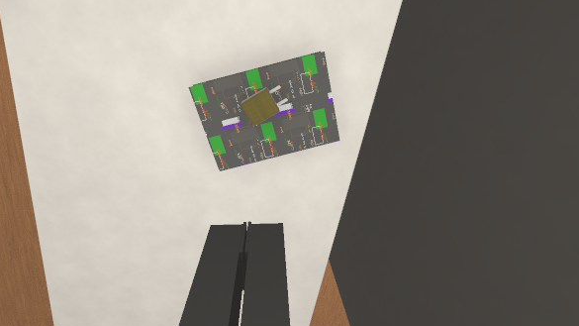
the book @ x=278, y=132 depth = 0.4 m
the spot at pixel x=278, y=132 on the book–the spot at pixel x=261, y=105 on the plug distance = 0.06 m
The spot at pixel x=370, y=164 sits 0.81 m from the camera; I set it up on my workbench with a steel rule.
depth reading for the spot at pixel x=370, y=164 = 0.81 m
